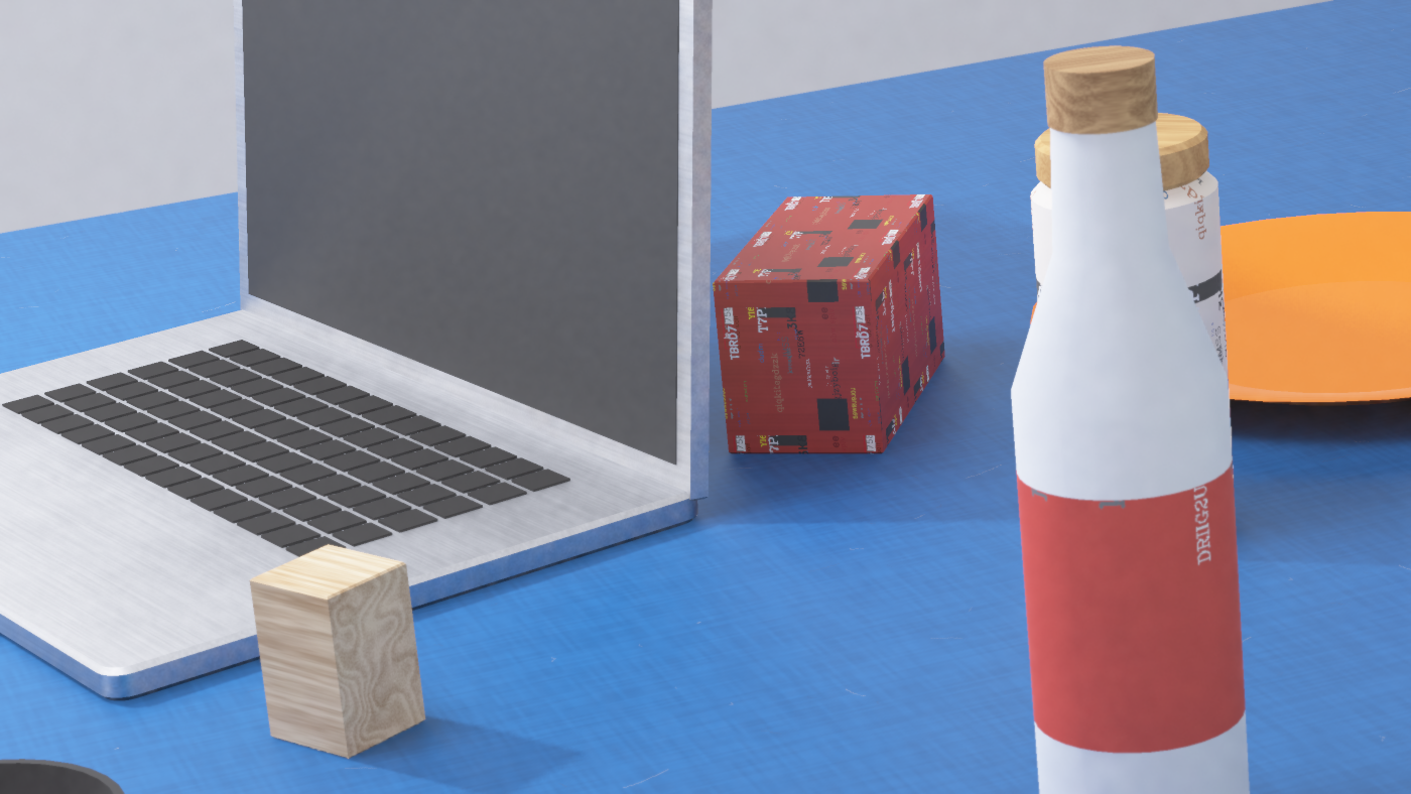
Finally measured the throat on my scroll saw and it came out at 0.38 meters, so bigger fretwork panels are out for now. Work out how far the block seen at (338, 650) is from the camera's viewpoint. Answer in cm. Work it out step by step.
Physical size: about 5.0 cm
Edge pixels: (261, 662), (415, 641)
Size in the image = sqrt((415 - 261)^2 + (662 - 641)^2) = 155 px
Focal length: about 3840 px
Distance = focal length * physical size / size in the image = 3840 * 5.0 / 155 = 123.9 cm
